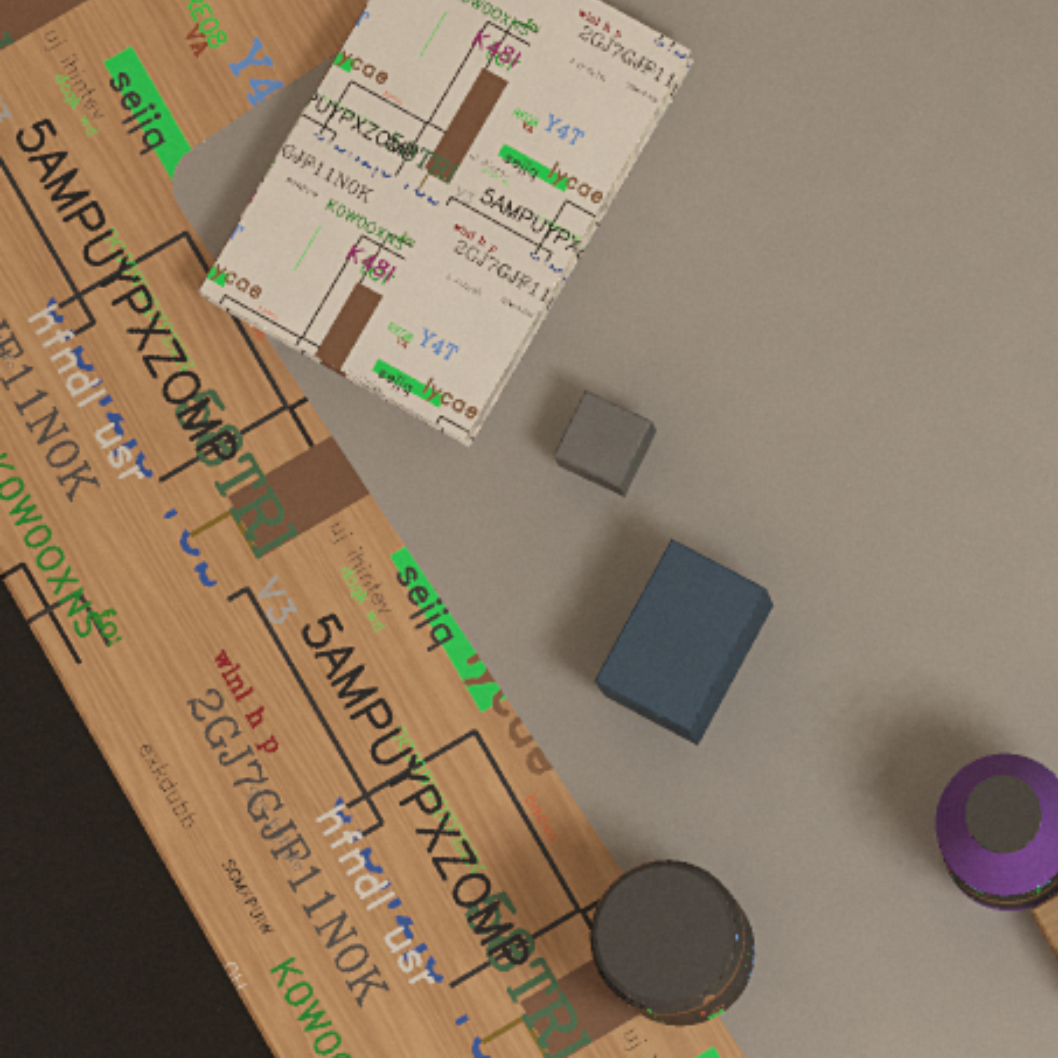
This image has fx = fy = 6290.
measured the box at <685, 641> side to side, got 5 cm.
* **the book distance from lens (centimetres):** 266
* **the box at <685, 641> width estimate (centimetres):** 5
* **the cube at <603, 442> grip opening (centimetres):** 3
